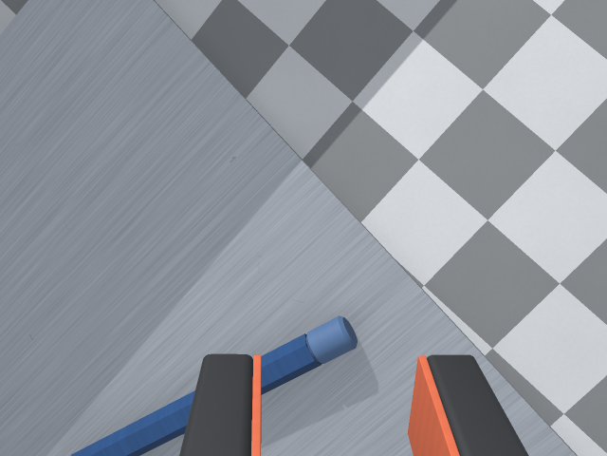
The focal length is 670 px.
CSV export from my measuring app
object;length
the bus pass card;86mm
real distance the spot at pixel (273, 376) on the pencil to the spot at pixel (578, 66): 120mm
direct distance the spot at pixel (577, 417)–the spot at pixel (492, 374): 25mm
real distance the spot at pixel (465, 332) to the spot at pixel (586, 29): 88mm
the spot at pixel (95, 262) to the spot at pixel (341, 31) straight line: 107mm
